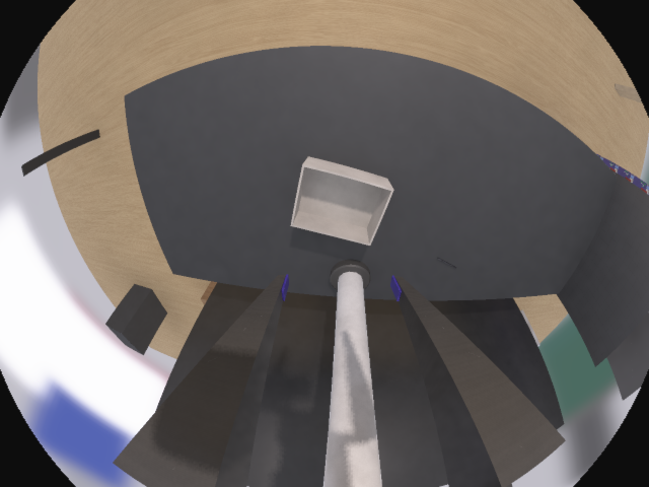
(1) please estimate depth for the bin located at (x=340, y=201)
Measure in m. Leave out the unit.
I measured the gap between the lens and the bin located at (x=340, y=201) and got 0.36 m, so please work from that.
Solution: 0.36
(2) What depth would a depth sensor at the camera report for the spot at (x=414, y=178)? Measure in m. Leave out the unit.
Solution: 0.325
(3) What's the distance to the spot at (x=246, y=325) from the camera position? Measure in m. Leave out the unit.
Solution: 0.078
